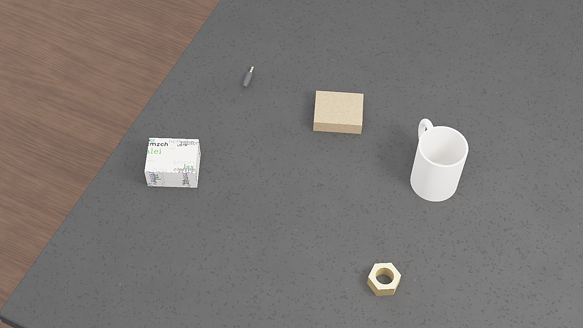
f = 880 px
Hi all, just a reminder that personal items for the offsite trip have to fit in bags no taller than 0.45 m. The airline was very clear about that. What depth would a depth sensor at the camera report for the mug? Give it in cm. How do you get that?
True size ≈ 11.0 cm
Opposite edges: (424, 198), (447, 126)
Size in the image = √((447 - 424)² + (198 - 126)²) = 76 px
Distance = focal length · true size / size in the image = 880 · 11.0 / 76 = 127.4 cm
